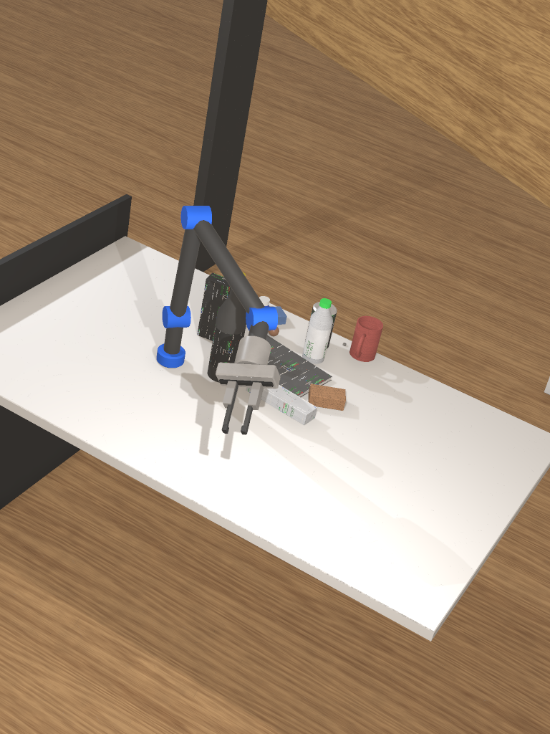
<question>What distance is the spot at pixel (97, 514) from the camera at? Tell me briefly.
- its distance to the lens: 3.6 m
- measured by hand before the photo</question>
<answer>According to the information above, 3.6 m.</answer>
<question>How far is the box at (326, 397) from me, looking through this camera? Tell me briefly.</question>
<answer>2.95 m.</answer>
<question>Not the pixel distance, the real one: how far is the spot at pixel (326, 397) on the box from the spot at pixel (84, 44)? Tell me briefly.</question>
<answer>Straight line: 4.39 m.</answer>
